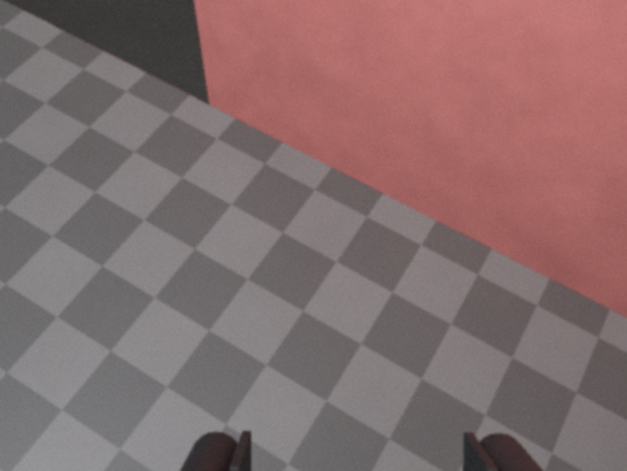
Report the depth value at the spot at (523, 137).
about 25 in
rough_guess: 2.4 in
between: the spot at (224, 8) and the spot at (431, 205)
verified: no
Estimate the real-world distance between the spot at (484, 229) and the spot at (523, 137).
about 6.6 in
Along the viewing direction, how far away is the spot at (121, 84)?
about 15 in
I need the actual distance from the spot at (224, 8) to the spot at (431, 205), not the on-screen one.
about 13.3 in
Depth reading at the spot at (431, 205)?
about 31.4 in
